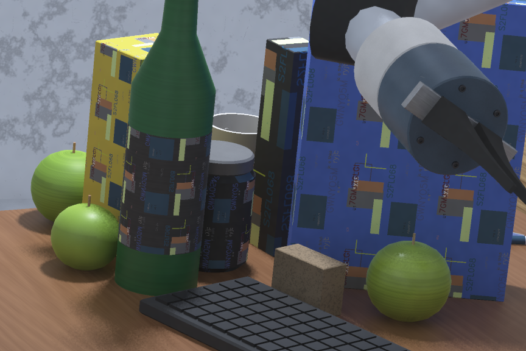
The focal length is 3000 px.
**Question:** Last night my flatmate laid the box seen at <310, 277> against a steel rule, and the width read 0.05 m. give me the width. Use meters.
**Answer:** 0.05 m

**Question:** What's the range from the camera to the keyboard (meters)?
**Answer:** 2.82 m

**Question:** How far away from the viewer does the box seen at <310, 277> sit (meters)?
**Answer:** 2.95 m

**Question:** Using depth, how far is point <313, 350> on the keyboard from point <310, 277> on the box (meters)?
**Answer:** 0.14 m

